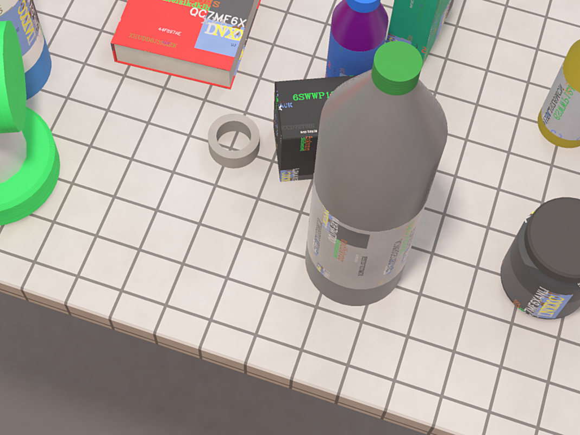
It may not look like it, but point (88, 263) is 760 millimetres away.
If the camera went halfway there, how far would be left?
380 millimetres
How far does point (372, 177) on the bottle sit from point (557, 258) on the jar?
180 millimetres
